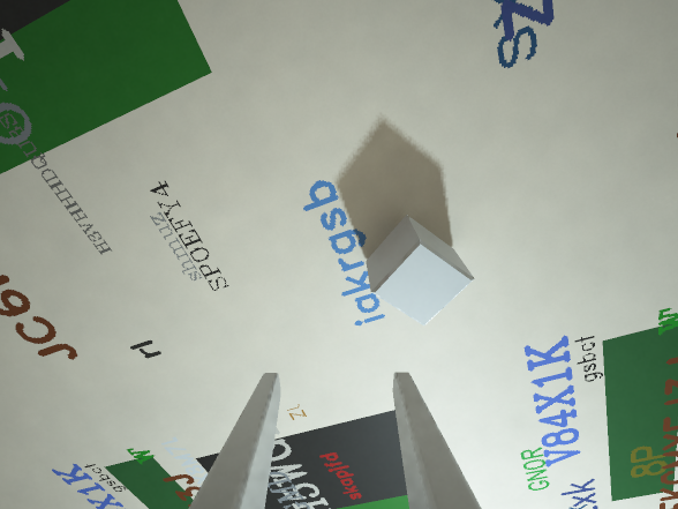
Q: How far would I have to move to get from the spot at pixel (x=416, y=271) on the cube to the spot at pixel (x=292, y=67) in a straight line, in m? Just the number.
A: 0.107
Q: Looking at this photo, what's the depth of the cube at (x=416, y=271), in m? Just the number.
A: 0.159
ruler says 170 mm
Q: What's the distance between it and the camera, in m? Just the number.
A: 0.17
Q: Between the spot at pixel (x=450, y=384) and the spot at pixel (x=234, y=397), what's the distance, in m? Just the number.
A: 0.161
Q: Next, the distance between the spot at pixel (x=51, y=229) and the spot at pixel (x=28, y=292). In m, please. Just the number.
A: 0.055
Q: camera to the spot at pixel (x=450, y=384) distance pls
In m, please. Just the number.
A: 0.254
